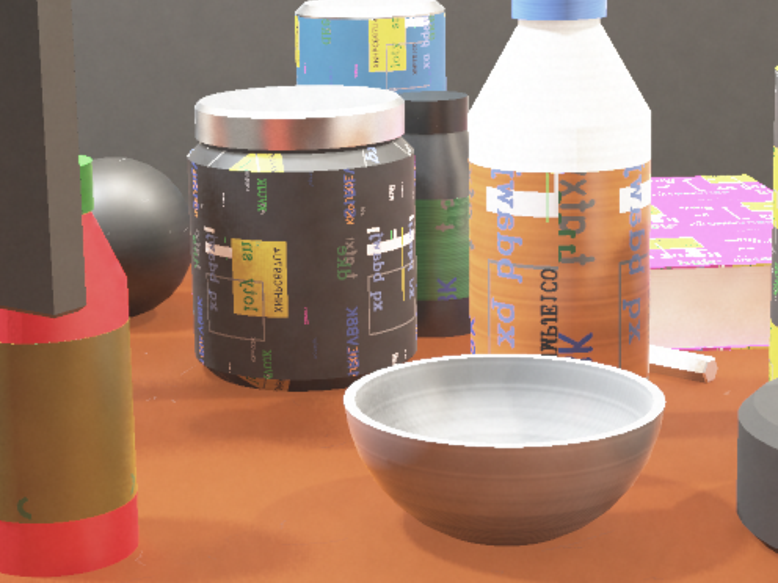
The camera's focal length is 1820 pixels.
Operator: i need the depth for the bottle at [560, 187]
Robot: ~56.6 cm
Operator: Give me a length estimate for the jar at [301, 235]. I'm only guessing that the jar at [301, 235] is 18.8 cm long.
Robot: ~11.4 cm
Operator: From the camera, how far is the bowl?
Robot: ~54.5 cm
